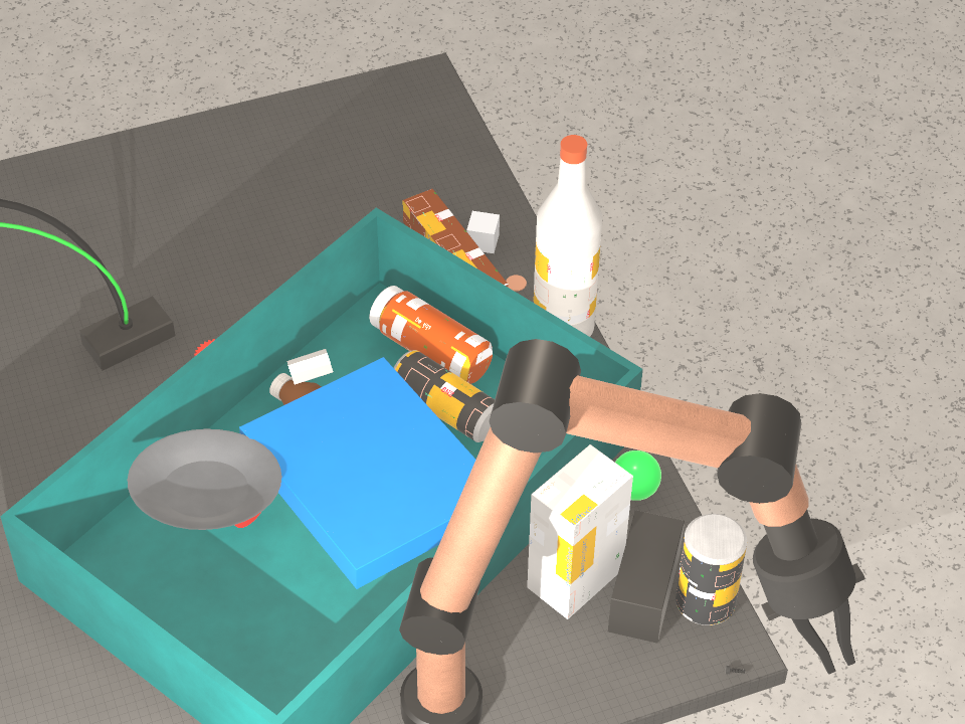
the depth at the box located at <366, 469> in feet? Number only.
7.3
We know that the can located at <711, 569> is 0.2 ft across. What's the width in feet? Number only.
0.2
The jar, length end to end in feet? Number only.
0.5
